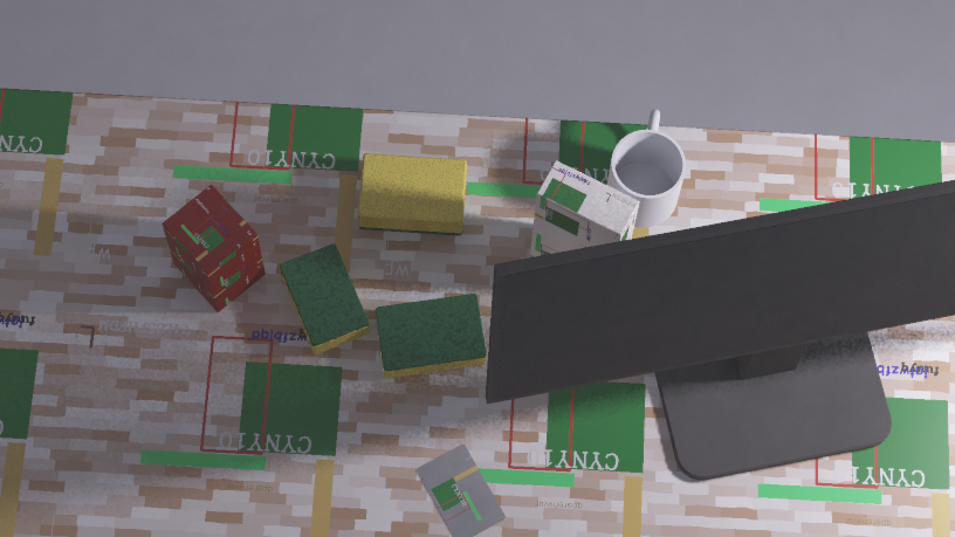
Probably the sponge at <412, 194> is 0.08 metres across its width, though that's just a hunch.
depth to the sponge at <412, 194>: 2.34 metres
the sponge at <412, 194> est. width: 0.1 metres
